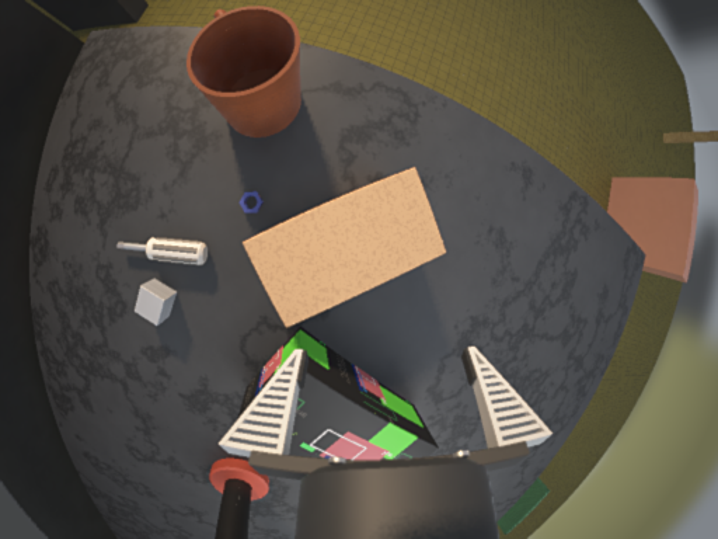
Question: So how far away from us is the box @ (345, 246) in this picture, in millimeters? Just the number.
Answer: 201

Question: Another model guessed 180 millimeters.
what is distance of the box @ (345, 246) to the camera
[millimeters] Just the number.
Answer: 201

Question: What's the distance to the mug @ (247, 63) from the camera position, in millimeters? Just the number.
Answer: 200

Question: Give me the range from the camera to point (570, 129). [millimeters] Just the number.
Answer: 1119

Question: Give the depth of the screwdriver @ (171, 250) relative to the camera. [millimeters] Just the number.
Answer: 224

